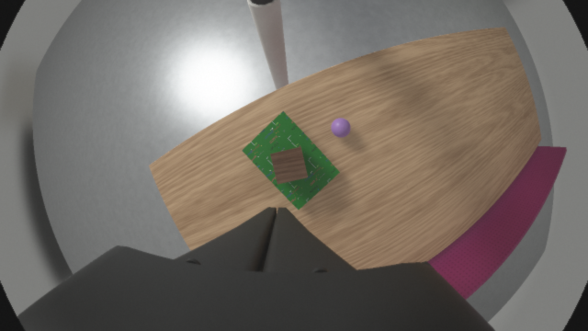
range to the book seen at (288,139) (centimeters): 40.6
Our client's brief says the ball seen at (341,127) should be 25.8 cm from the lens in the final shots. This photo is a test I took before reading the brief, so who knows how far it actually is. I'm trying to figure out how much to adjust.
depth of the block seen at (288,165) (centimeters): 35.4
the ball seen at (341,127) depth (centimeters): 39.1
